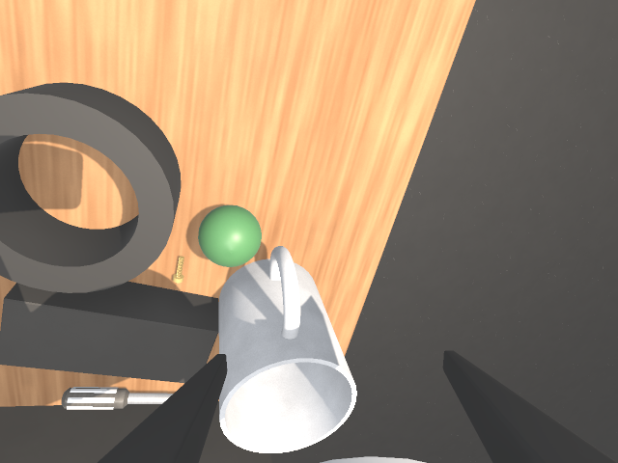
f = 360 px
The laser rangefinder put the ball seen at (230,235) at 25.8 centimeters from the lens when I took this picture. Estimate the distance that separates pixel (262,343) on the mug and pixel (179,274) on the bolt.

It comes to 11.1 centimeters.

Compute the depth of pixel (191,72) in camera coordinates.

24.6 centimeters.

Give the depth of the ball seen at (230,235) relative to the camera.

The depth is 25.8 centimeters.

